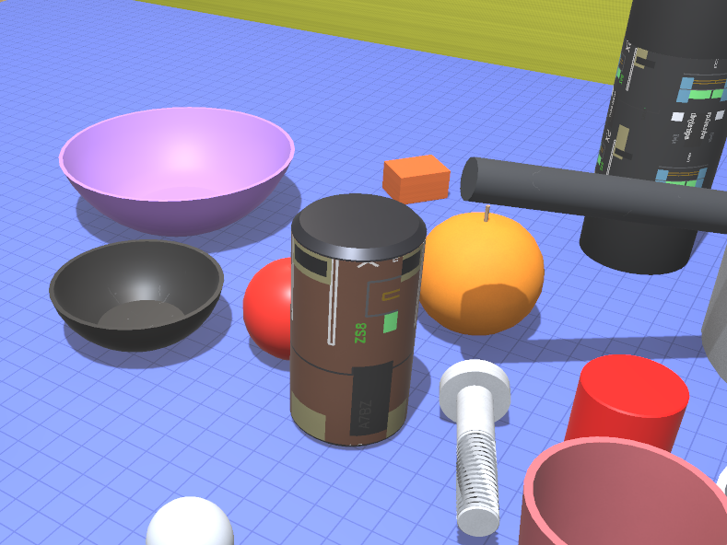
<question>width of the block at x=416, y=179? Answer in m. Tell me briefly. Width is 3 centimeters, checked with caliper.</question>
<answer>0.03 meters, as you mentioned.</answer>
